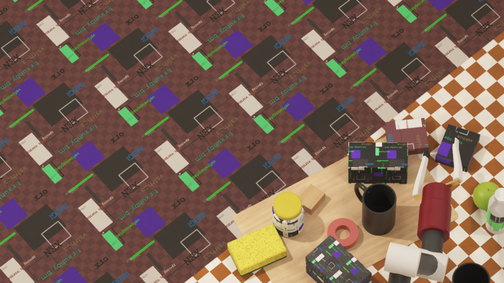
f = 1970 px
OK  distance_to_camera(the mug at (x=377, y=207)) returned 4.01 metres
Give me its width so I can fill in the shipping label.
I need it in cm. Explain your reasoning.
Distance ≈ 401.0 cm (your figure)
Opposite edges: (362, 209), (395, 209)
Size in pixels = 395 - 362 = 33 px
Real size = distance * size in pixels / focal length = 401.0 * 33 / 1970 = 6.7 cm
